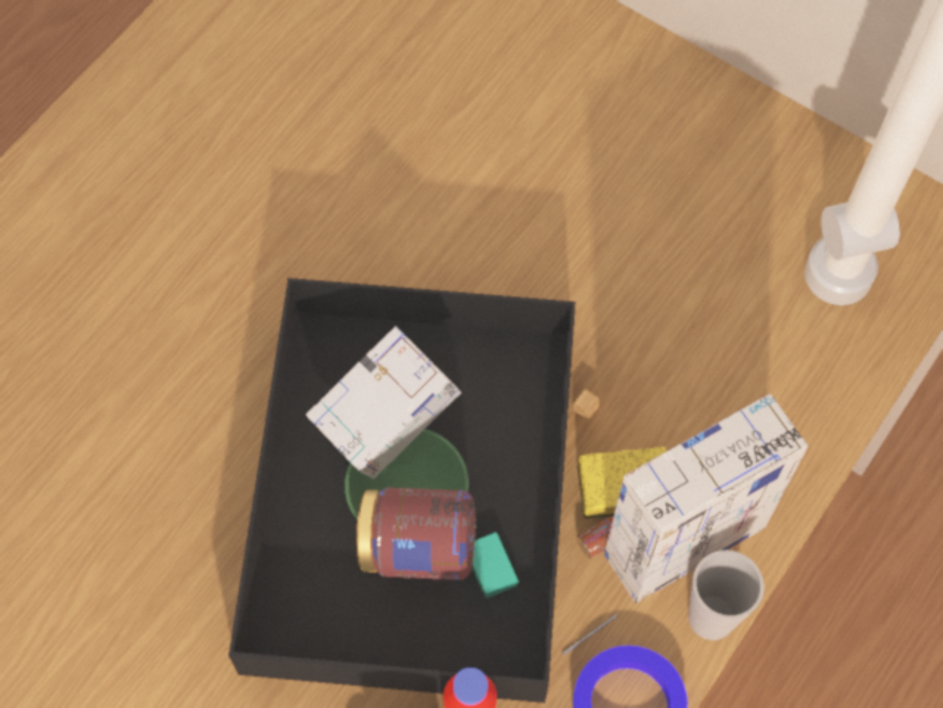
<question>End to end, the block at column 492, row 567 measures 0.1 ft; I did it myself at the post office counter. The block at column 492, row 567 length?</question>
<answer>0.1 ft</answer>
